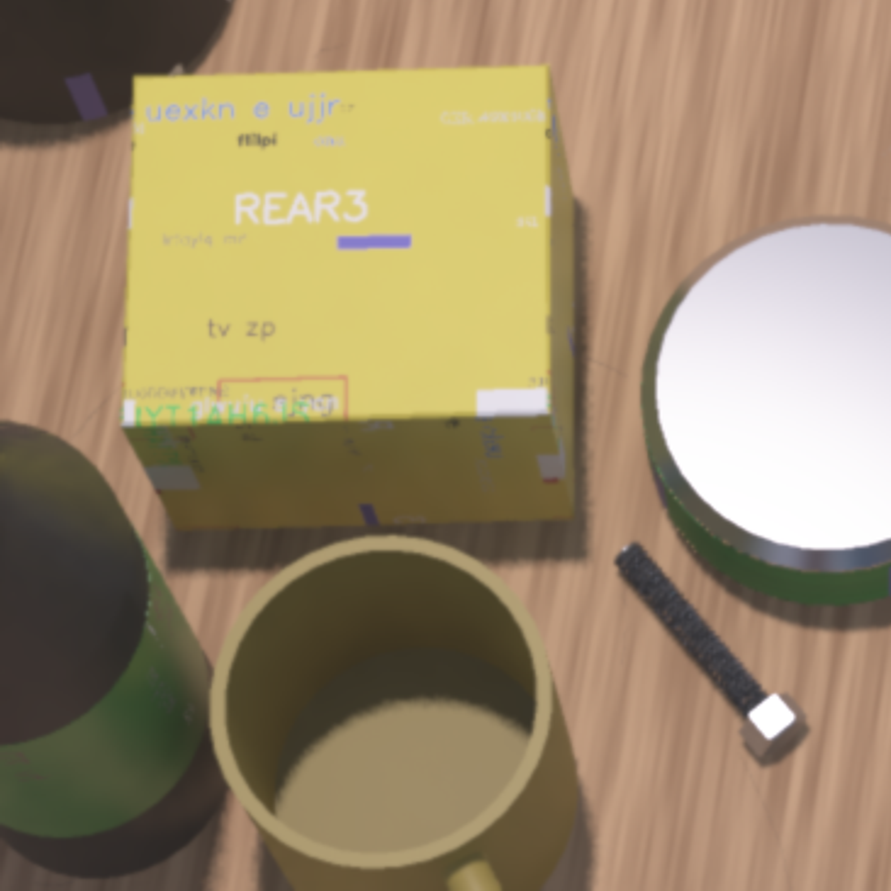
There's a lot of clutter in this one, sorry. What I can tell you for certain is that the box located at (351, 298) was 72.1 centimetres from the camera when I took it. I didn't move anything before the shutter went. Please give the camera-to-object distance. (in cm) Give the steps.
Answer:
Distance from the camera = 72.1 cm, as given
No estimate is needed, so the answer is 72.1 cm.
